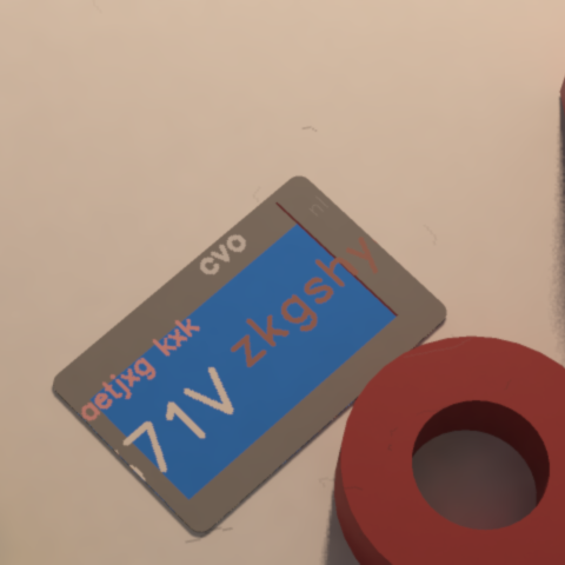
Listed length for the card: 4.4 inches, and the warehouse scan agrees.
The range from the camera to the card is 28.1 inches.
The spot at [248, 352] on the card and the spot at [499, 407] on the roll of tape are 3.3 inches apart.
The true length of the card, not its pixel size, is 4.4 inches.
